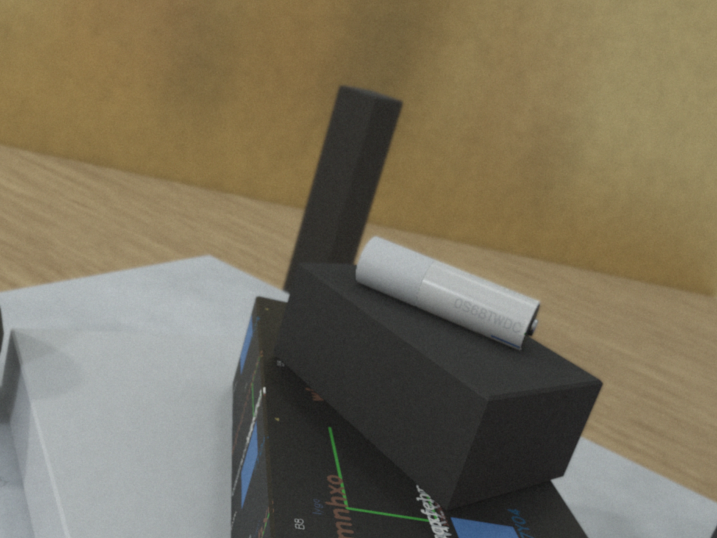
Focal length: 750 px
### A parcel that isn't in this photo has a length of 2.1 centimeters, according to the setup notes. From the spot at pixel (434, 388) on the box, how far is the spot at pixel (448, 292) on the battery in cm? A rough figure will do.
Approximately 3 centimeters.

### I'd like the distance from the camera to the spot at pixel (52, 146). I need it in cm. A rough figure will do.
298 centimeters or so.

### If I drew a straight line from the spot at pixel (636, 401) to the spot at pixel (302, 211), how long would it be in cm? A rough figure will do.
Close to 166 centimeters.

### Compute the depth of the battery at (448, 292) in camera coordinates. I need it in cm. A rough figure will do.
About 20 centimeters.

